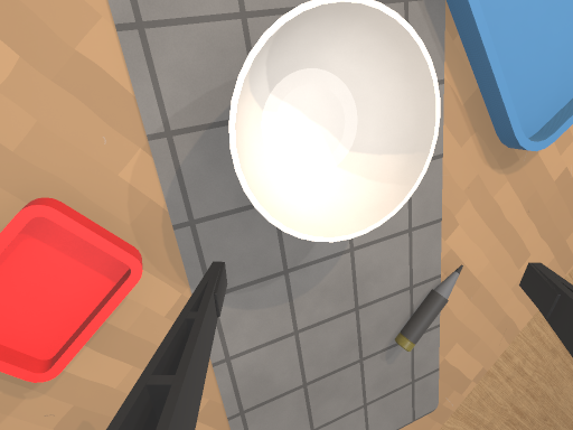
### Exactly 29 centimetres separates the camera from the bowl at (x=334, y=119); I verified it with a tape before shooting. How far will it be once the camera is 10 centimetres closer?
19 centimetres

